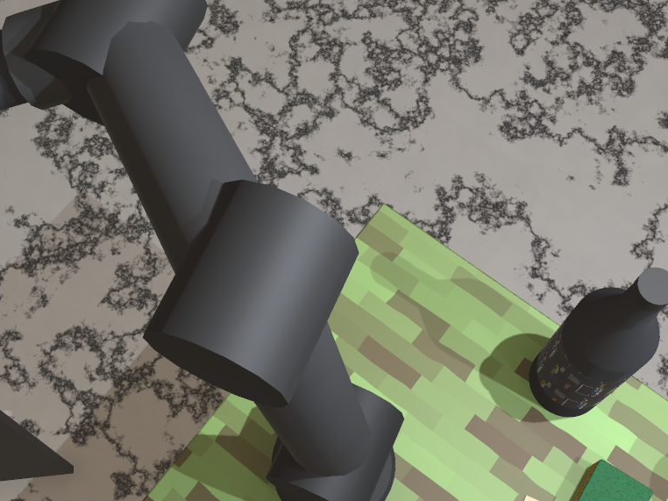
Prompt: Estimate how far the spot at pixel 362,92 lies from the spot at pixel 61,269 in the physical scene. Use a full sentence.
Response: A string stretched from the spot at pixel 61,269 to the spot at pixel 362,92 would measure 74.3 cm.

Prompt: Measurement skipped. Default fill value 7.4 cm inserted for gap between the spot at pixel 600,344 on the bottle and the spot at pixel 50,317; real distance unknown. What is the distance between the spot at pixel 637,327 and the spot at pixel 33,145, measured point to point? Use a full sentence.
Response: The segment joining the spot at pixel 637,327 and the spot at pixel 33,145 has a length of 164.1 cm.

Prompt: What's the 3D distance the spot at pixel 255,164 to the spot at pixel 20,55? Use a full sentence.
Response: From the spot at pixel 255,164 to the spot at pixel 20,55 it is 148.6 cm.

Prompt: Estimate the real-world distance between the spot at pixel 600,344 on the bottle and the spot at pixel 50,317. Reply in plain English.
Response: Straight-line distance, the spot at pixel 600,344 on the bottle to the spot at pixel 50,317: 142.6 cm.

